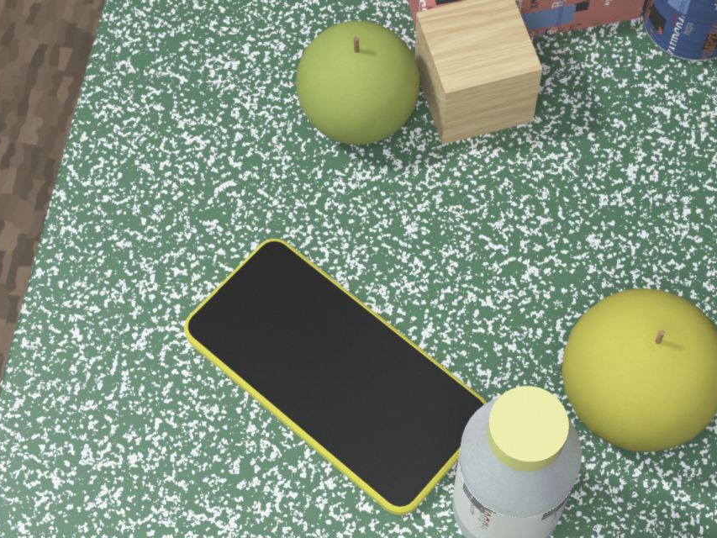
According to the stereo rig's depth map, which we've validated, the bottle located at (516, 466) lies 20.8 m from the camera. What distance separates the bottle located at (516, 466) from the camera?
It looks closer to 20.8 in, so I'd double-check that 20.8 m.
